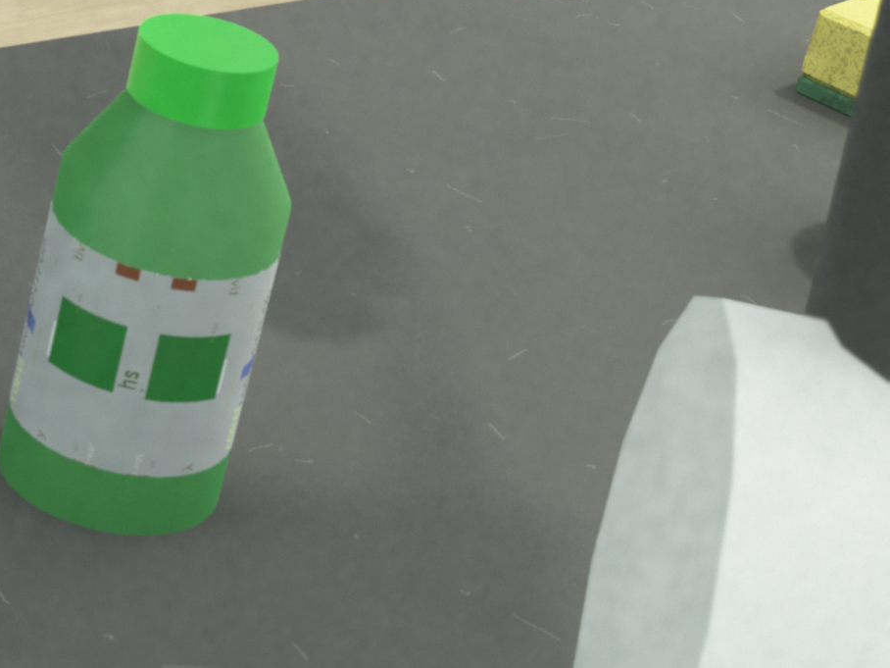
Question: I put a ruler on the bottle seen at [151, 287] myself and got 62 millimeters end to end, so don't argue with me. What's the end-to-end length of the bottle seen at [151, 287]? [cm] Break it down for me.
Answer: Actual size ≈ 6.2 cm (as stated)
No estimate is needed, so the answer is 6.2 cm.
